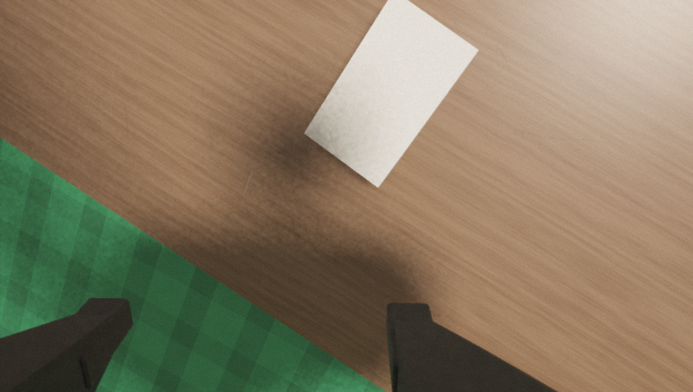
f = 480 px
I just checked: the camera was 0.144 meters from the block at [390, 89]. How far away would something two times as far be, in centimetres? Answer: 28.8 centimeters.
